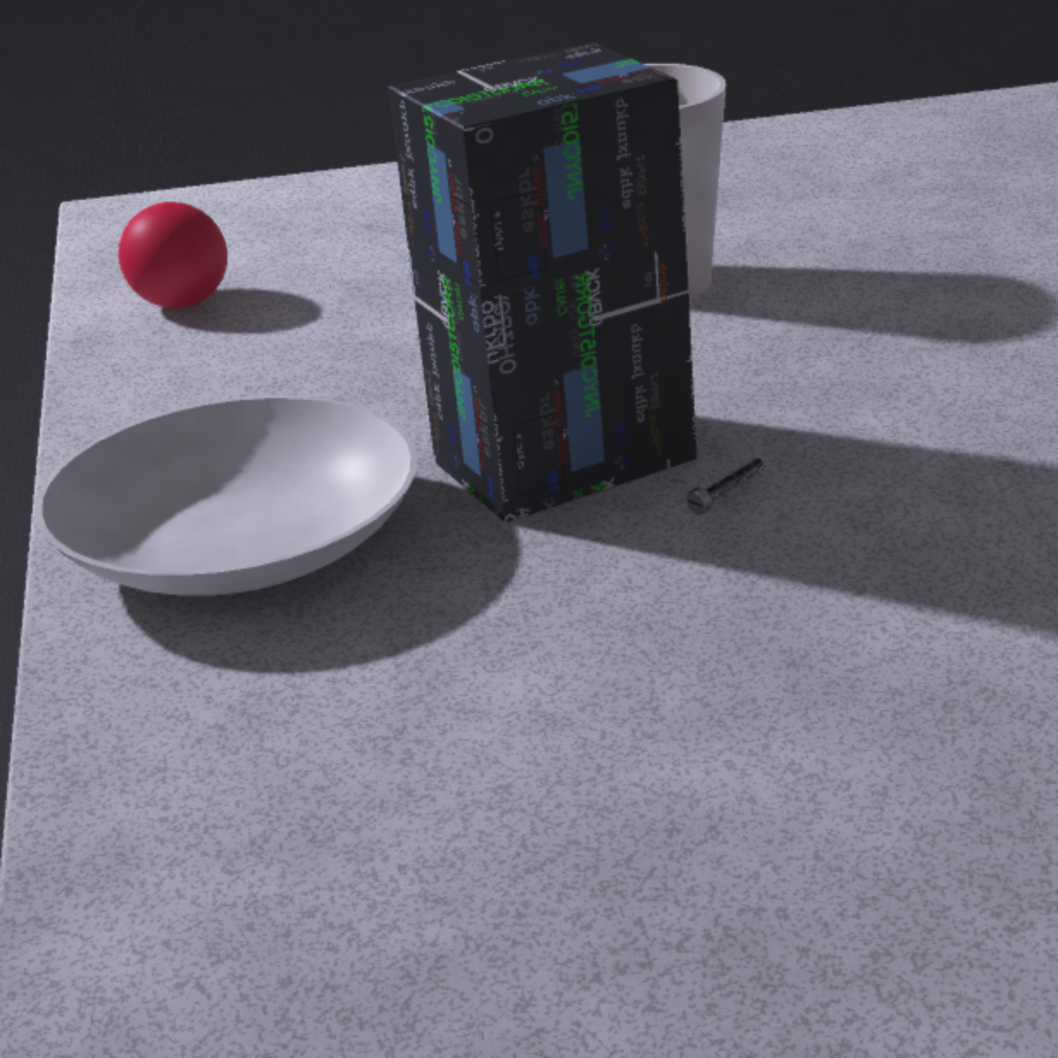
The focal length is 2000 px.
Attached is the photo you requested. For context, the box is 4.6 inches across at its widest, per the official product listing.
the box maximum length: 7.4 inches.
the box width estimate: 4.6 inches.
